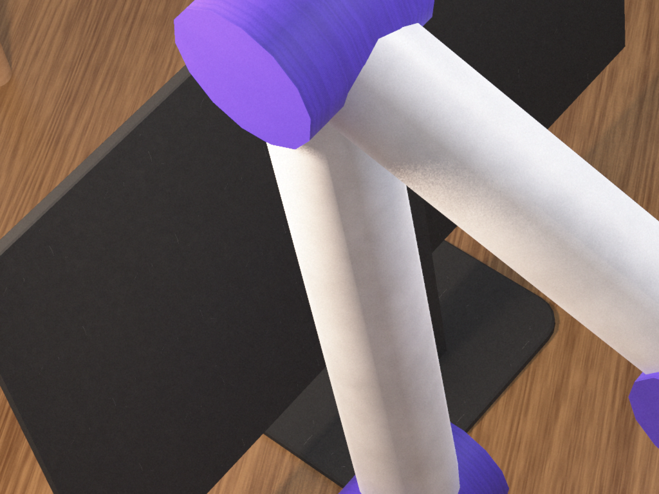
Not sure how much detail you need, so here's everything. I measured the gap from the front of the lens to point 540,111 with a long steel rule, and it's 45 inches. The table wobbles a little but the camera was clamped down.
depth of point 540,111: 45 inches
